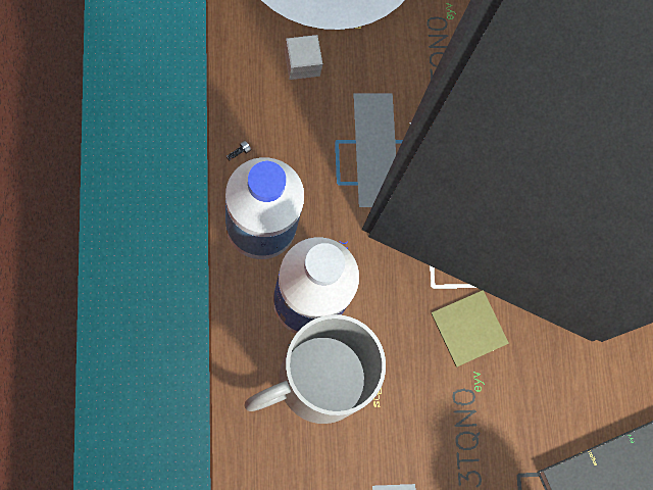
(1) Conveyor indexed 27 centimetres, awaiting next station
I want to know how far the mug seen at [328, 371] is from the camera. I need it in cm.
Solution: I'd estimate 85.6 centimeters.
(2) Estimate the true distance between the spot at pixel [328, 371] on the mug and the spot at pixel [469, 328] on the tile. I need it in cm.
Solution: It's about 13.6 centimeters.
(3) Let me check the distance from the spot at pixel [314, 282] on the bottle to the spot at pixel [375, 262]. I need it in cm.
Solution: roughly 17 centimeters
